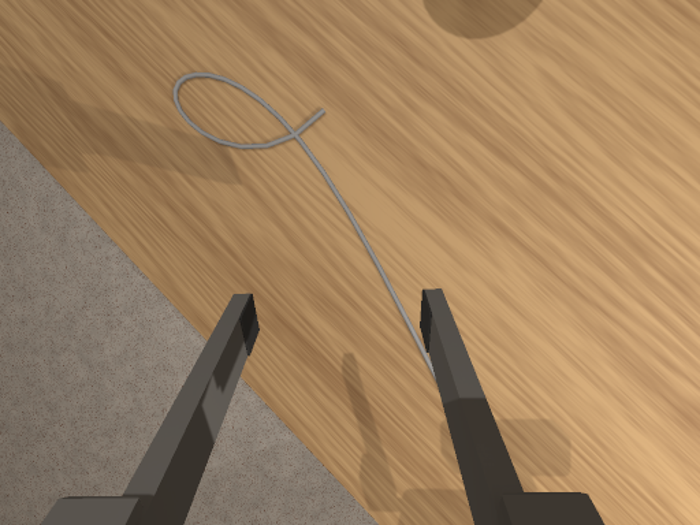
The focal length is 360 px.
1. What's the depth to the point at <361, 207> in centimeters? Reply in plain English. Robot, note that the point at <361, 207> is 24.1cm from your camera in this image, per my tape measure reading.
24.1 centimetres, going by the figure you gave.
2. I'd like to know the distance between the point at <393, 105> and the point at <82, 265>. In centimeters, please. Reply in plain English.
I get 148.1 centimetres.
